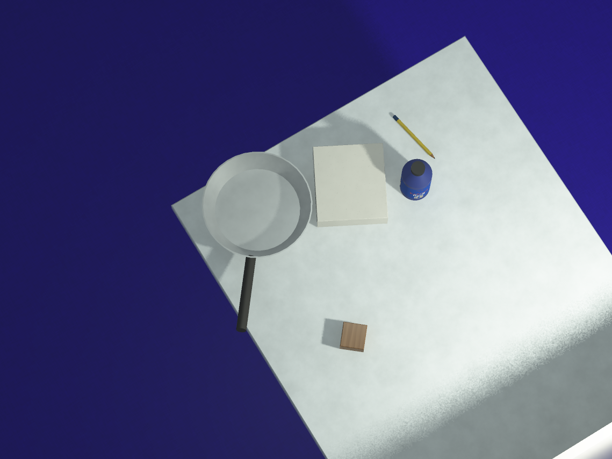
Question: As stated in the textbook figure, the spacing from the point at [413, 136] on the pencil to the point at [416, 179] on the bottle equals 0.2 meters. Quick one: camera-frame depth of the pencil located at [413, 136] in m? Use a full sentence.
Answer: The depth of the pencil located at [413, 136] is 5.24 meters.

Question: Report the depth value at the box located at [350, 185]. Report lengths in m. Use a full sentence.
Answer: The box located at [350, 185] has a depth from the camera of 5.15 meters.

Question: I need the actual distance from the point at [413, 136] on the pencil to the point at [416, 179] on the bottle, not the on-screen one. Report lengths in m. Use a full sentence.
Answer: The segment joining the point at [413, 136] on the pencil and the point at [416, 179] on the bottle has a length of 0.2 meters.

